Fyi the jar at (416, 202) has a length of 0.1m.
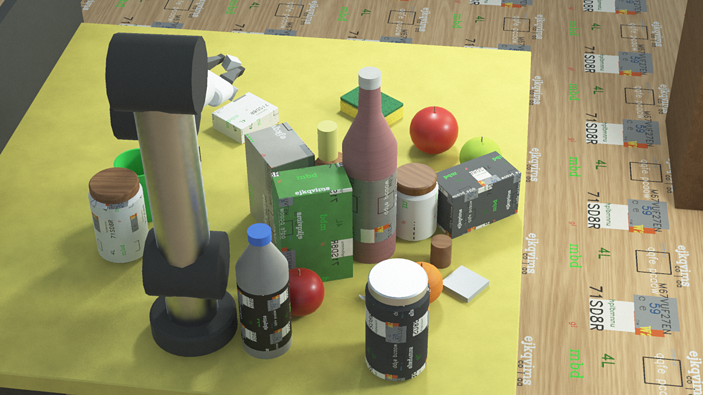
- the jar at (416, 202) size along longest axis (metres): 0.1
